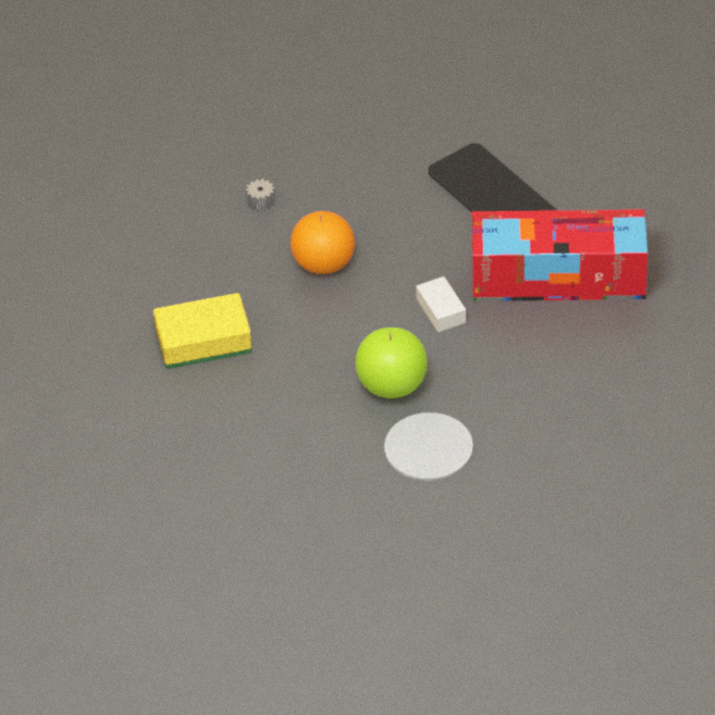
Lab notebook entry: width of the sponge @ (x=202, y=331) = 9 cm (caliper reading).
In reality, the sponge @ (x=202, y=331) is 9 cm wide.
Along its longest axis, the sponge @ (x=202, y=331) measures 13 cm.
